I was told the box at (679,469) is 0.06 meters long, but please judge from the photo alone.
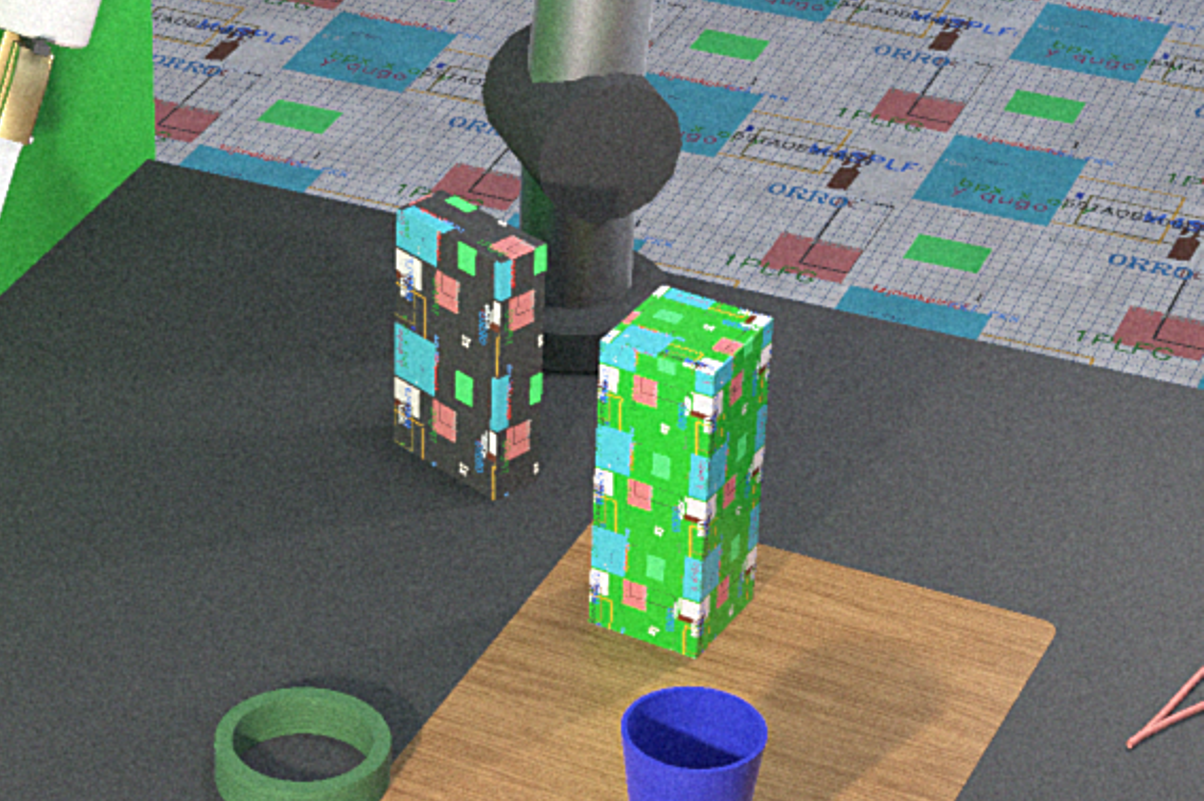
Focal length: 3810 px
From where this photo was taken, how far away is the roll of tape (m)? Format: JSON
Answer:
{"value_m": 1.99}
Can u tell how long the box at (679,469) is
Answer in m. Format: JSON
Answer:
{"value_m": 0.2}
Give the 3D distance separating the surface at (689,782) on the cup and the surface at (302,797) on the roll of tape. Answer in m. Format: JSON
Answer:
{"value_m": 0.21}
